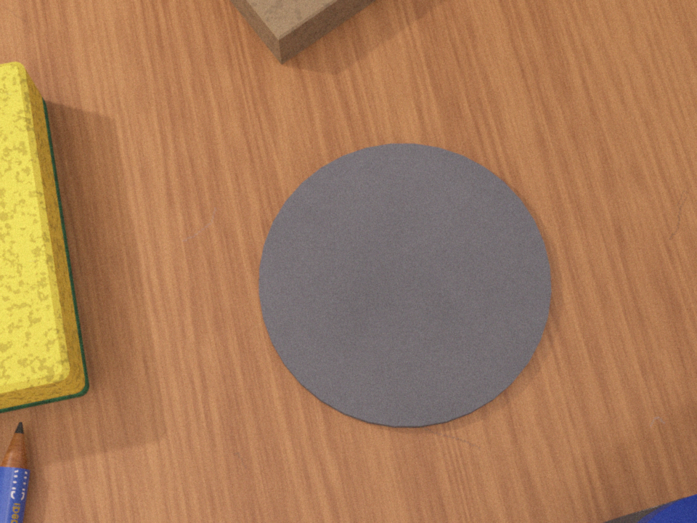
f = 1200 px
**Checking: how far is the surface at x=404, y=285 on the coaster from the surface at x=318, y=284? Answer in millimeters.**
approximately 30 mm

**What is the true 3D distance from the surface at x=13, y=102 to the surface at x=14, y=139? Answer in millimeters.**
approximately 13 mm

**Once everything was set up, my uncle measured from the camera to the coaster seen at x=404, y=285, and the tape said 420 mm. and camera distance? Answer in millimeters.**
420 mm

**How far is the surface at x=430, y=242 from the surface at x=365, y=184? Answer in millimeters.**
approximately 32 mm

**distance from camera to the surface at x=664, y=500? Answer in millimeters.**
approximately 404 mm

